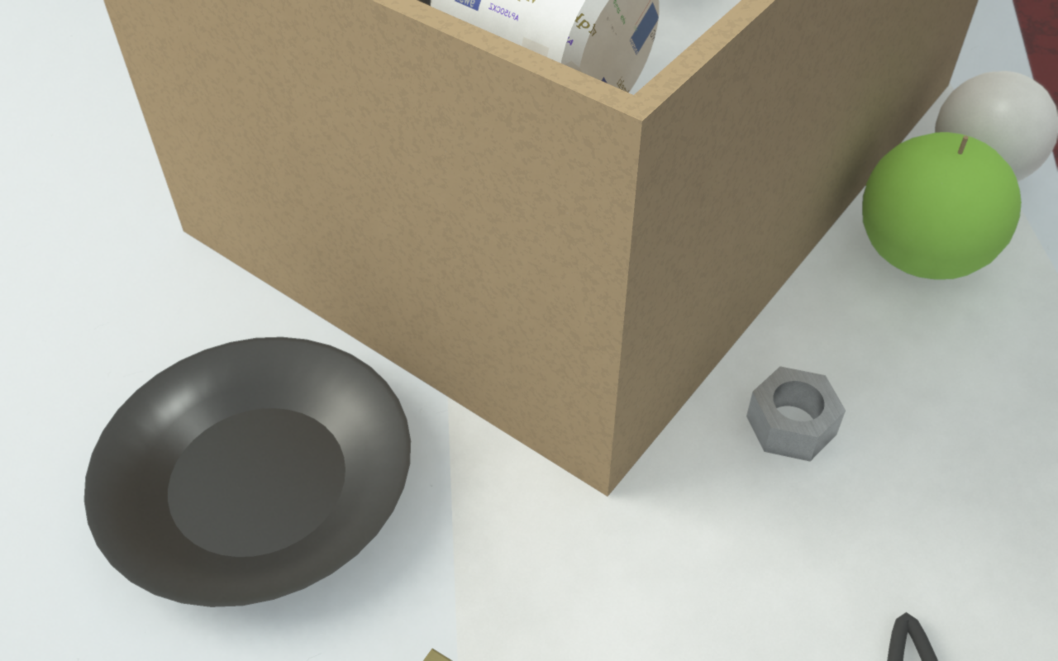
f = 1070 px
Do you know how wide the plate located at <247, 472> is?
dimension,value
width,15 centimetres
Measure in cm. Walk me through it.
True span ≈ 15.0 cm (as stated)
No estimate is needed, so the answer is 15.0 cm.
